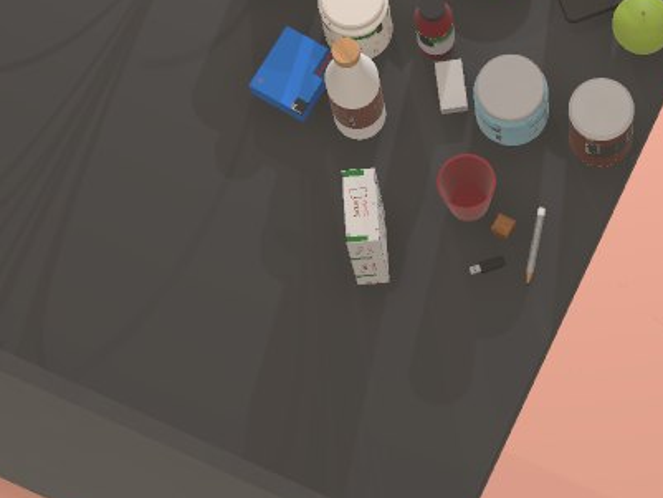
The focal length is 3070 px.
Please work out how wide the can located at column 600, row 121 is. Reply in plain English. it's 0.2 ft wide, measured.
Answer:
The width across the can located at column 600, row 121 works out to 0.2 ft.
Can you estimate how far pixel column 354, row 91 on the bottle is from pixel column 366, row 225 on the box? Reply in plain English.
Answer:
The direct distance between pixel column 366, row 225 on the box and pixel column 354, row 91 on the bottle works out to 0.5 ft.
